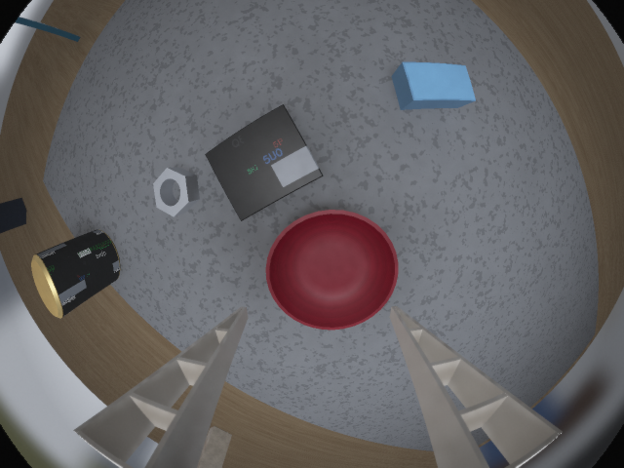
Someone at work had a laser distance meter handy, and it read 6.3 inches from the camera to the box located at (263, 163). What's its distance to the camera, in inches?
6.3 inches.
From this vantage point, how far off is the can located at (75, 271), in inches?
5.5 inches.
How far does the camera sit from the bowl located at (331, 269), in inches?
7.8 inches.
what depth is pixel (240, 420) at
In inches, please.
51.6 inches.
